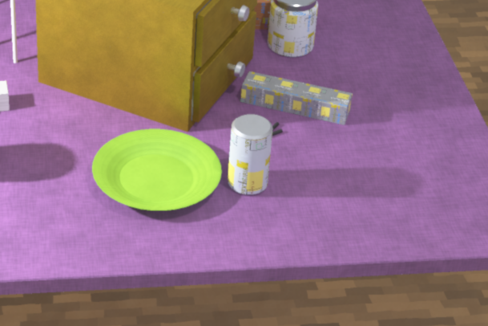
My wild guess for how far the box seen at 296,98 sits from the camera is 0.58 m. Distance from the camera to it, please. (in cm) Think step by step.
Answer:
Actual size ≈ 19.5 cm
Endpoints: (242, 85), (350, 109)
Size in the image = √((350 − 242)² + (109 − 85)²) = 111 px
Focal length ≈ 1310 px
Depth = focal length × actual size / size in the image = 1310 × 19.5 / 111 = 230.1 cm
